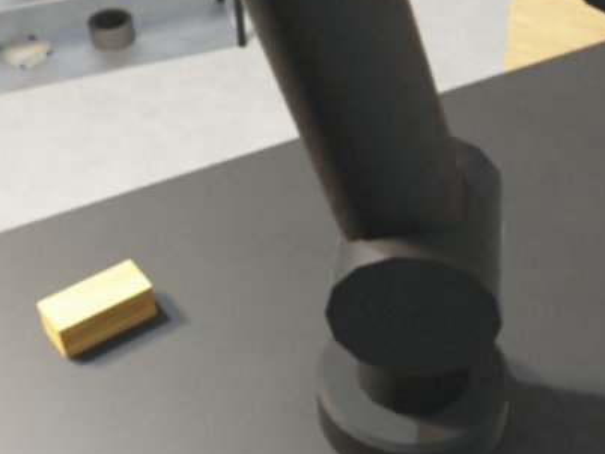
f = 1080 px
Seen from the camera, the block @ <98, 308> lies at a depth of 64.7 cm.
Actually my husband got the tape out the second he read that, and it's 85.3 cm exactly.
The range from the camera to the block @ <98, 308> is 85.3 cm.
